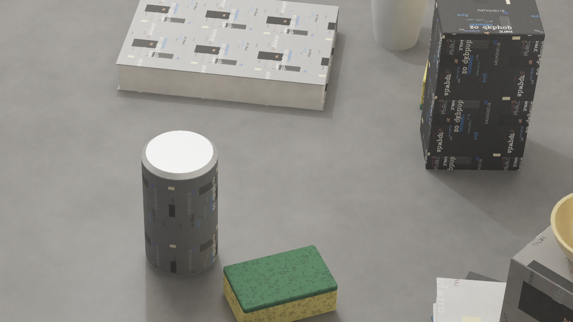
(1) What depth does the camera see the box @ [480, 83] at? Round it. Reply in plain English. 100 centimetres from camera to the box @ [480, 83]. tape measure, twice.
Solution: The depth is 100 centimetres.
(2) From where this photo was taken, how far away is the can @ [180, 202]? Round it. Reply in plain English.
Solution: Depth: 91 centimetres.
